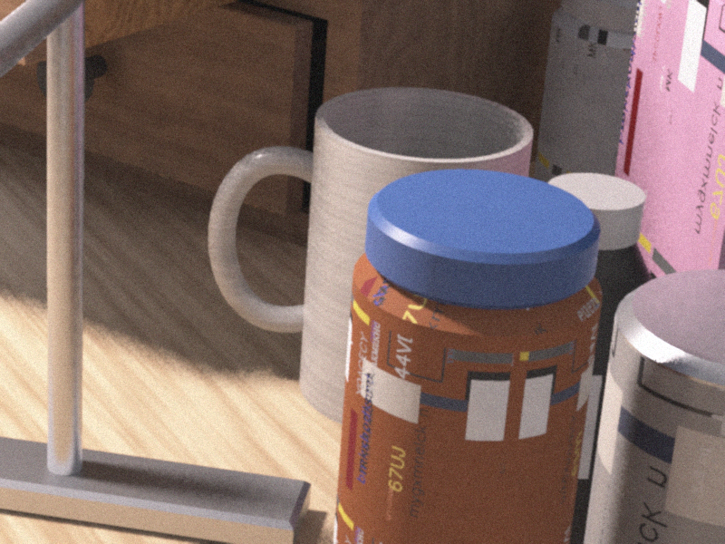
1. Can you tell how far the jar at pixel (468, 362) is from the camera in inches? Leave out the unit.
17.7
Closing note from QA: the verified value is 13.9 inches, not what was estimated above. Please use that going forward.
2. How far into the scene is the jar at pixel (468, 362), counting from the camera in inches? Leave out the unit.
13.9
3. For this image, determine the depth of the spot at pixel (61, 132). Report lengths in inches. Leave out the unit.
17.2
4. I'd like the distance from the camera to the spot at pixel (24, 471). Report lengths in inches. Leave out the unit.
18.7
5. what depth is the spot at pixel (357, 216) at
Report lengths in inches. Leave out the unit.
19.7
